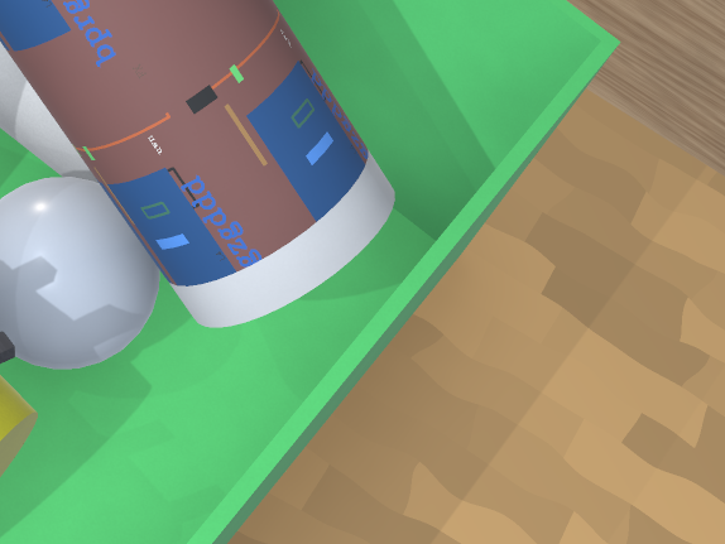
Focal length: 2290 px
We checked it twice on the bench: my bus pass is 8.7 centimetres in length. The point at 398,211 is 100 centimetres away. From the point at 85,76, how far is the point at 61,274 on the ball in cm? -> 9.2
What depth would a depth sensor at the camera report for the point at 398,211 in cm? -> 100
